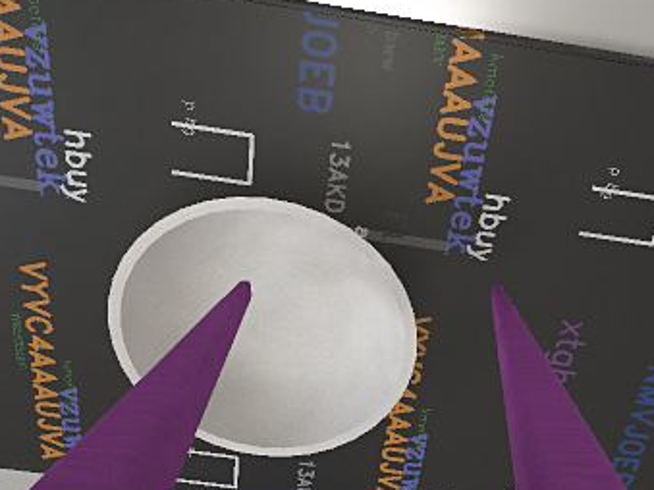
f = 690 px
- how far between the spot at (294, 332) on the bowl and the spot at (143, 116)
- 2.7 inches
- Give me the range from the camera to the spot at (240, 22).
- 6.4 inches
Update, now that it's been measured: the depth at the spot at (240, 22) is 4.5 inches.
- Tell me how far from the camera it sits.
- 4.5 inches
